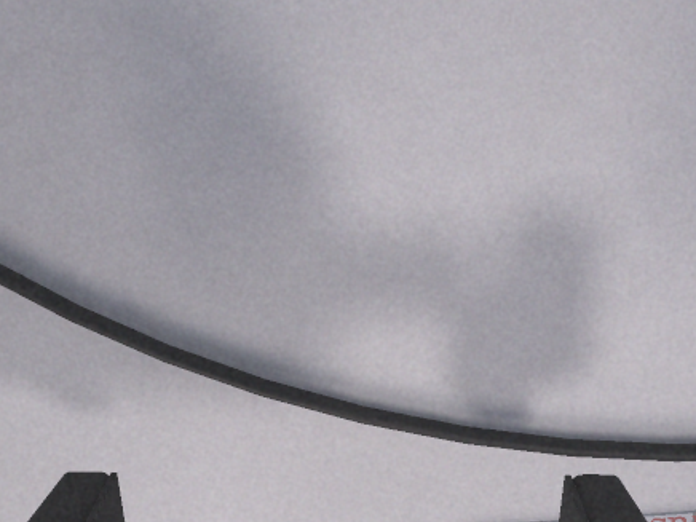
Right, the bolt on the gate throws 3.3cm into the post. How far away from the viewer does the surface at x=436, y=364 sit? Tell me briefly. Approximately 14.3cm.
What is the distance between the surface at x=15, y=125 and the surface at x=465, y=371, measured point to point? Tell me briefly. roughly 9.4cm
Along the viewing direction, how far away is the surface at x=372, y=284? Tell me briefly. I'd say 13.8cm.
